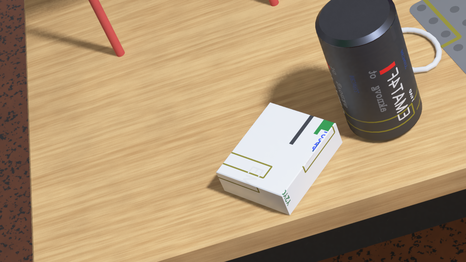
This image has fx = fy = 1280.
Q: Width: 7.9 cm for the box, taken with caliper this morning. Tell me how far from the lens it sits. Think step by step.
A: True size ≈ 7.9 cm, as given
Endpoints: (246, 132), (314, 181)
Apparent size = √((314 − 246)² + (181 − 132)²) = 84 px
Distance from the camera = focal length × true size / apparent size = 1280 × 7.9 / 84 = 120.4 cm
